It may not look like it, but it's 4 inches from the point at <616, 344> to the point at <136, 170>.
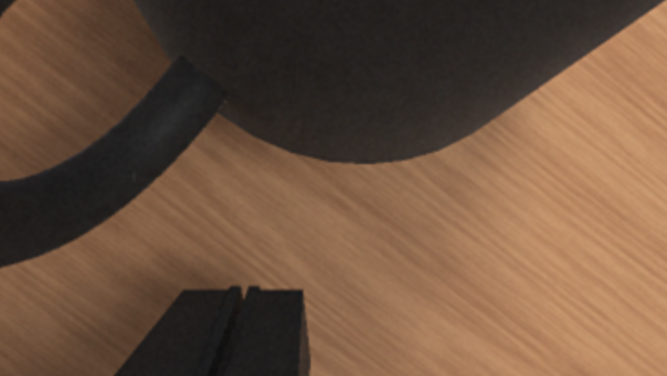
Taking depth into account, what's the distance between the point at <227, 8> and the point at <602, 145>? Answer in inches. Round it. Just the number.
4
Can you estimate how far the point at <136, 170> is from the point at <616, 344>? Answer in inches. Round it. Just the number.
4
